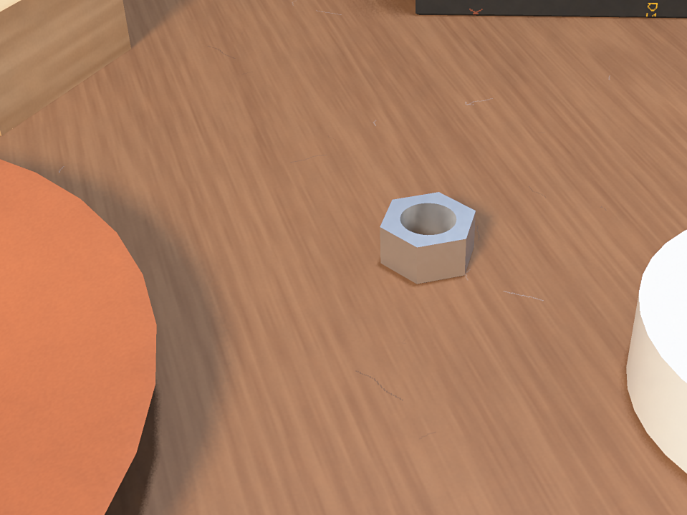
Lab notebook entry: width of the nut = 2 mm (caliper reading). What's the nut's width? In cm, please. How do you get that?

2 mm can't be right, so I'll go by the picture.
Depth ≈ 23.9 cm
Endpoints: (380, 239), (474, 237)
Size in pixels = √((474 - 380)² + (239 - 237)²) = 94 px
Focal length ≈ 1090 px
Physical size = depth × size in pixels / focal length = 23.9 × 94 / 1090 = 2.1 cm
